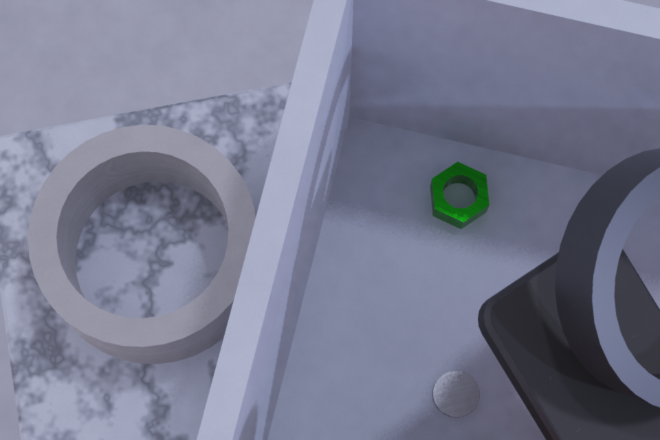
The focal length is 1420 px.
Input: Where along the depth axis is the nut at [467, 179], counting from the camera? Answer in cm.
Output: The range from the camera to the nut at [467, 179] is 66.9 cm.
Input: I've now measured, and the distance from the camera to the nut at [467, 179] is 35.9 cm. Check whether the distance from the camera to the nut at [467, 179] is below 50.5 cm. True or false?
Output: true
